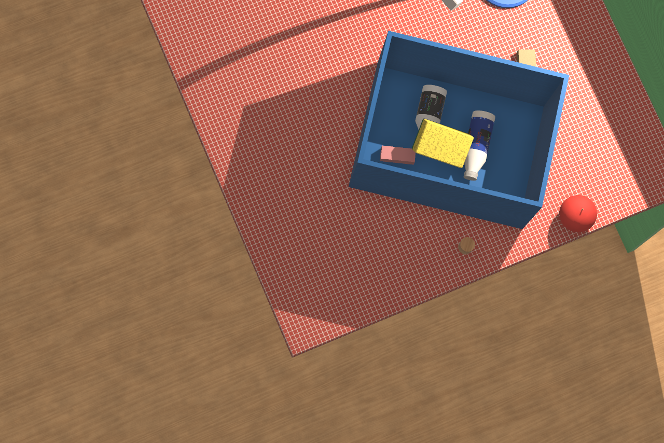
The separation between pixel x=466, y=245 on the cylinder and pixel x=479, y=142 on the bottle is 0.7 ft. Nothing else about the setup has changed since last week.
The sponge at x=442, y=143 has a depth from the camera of 11.2 ft.
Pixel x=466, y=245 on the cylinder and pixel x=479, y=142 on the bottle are 0.7 ft apart.
